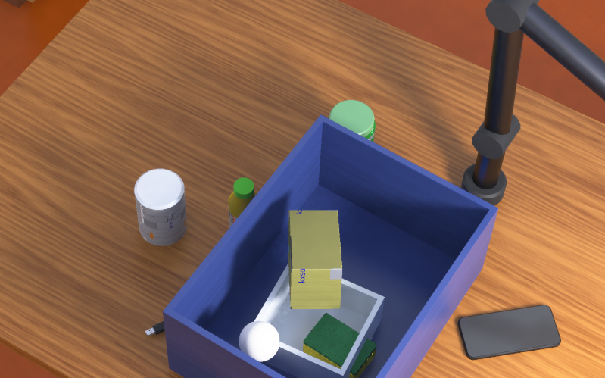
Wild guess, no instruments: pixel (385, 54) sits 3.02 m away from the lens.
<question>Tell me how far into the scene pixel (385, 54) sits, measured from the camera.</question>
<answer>2.33 m</answer>
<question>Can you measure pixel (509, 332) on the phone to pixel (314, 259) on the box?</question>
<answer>0.34 m</answer>
